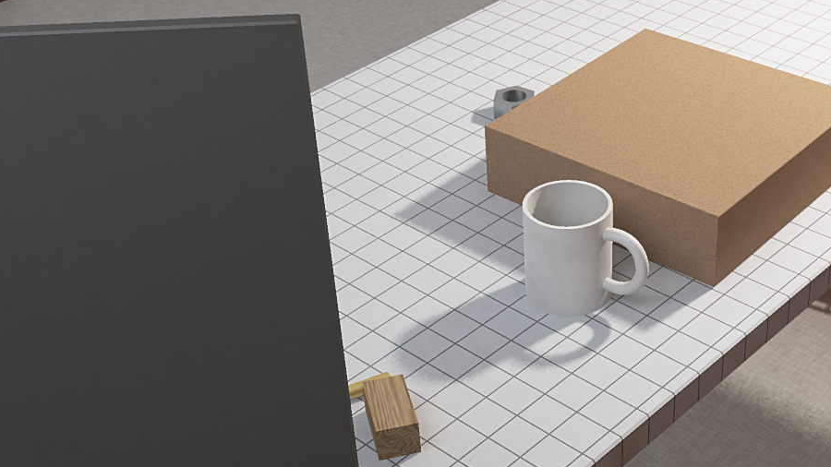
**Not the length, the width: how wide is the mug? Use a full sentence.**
For the mug, the width is 9 centimeters.

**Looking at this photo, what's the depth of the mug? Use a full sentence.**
The camera sees the mug at a depth of 104.3 centimeters.

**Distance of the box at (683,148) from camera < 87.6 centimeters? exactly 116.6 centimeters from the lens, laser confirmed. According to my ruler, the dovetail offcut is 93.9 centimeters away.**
no

